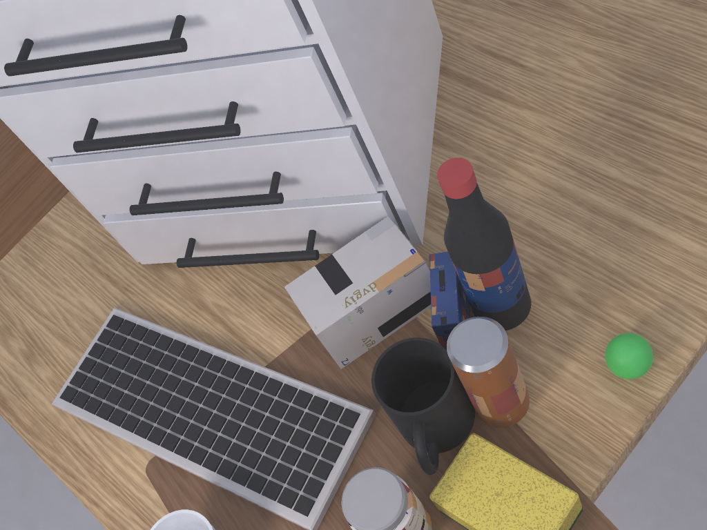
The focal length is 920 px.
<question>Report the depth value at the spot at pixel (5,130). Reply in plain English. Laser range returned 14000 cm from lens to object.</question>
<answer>I think there's been a mix-up: it looks like 194 cm, not 14000 cm.</answer>
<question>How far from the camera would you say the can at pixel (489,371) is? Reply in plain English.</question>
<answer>77.4 cm.</answer>
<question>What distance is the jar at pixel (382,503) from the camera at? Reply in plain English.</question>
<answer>It's 77.4 cm away.</answer>
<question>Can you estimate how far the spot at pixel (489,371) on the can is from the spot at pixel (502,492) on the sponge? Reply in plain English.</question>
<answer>It's about 11.5 cm.</answer>
